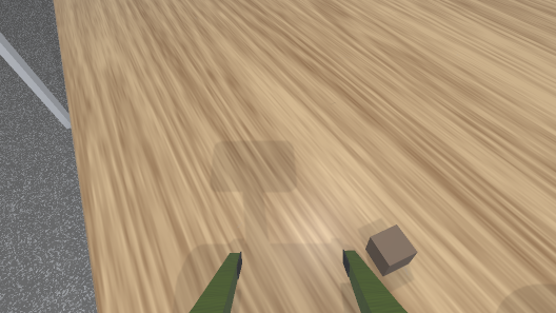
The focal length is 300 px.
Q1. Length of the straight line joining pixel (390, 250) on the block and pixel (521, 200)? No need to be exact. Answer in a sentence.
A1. The direct distance between pixel (390, 250) on the block and pixel (521, 200) works out to 11 centimetres.

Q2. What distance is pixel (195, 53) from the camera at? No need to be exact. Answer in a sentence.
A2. The scene depth at pixel (195, 53) is 35 centimetres.

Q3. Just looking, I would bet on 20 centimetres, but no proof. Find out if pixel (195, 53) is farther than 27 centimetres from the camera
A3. yes

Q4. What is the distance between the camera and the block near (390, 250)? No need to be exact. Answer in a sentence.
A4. Seen from the camera, the block near (390, 250) lies at a depth of 17 centimetres.

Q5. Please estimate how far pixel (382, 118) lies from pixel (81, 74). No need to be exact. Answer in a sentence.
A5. The direct distance between pixel (382, 118) and pixel (81, 74) works out to 33 centimetres.

